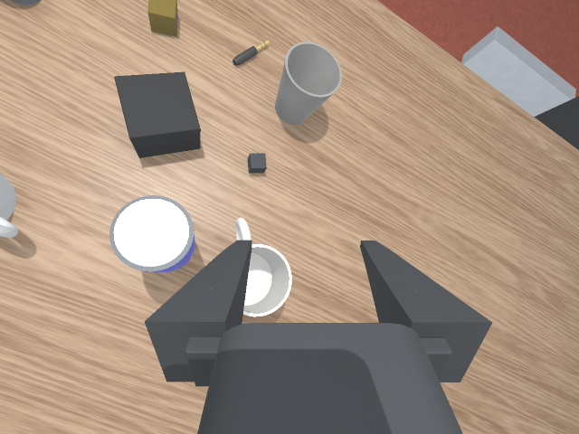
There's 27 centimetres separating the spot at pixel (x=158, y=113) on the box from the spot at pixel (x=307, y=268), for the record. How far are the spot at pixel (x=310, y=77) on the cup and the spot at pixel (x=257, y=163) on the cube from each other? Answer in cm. about 15.1 centimetres
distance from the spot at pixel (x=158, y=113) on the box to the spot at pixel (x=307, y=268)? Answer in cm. 27 centimetres
